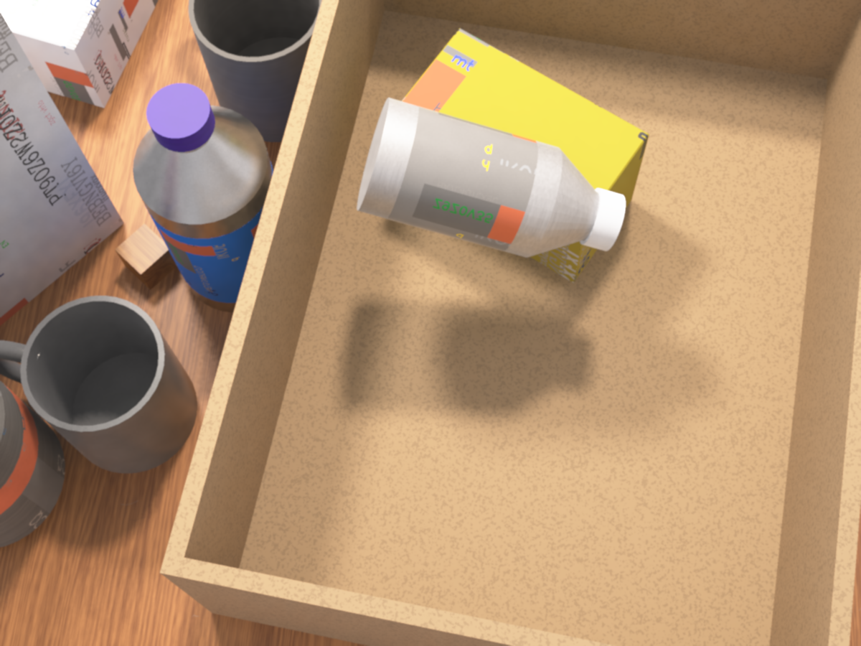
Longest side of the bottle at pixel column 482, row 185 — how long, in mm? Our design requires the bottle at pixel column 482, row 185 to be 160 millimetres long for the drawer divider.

About 131 mm.

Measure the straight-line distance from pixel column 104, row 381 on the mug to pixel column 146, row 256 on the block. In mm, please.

About 76 mm.

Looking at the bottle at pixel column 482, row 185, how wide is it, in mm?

About 57 mm.

